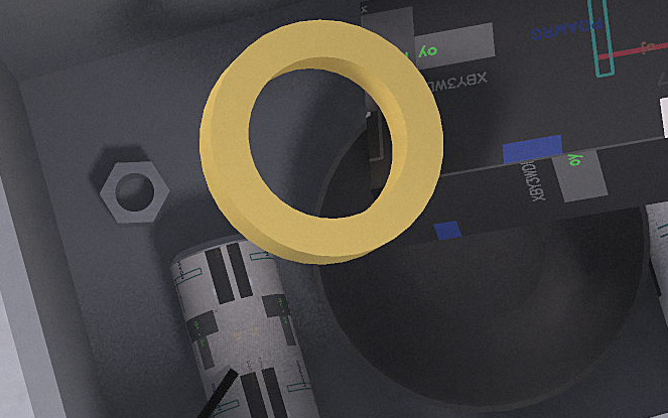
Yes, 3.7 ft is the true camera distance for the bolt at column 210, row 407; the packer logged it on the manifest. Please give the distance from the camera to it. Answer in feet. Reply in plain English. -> No need to estimate: it's 3.7 ft.
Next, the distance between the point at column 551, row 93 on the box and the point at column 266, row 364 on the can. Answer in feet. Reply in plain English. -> I get 0.6 ft.
